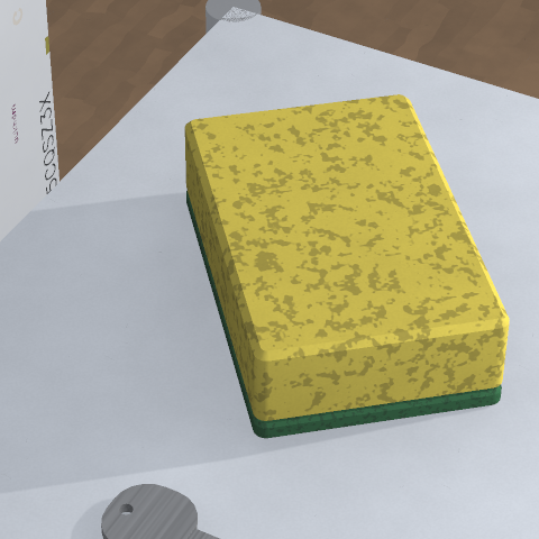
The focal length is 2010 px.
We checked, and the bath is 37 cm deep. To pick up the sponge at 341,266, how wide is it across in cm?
8 cm
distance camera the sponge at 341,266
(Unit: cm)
58 cm
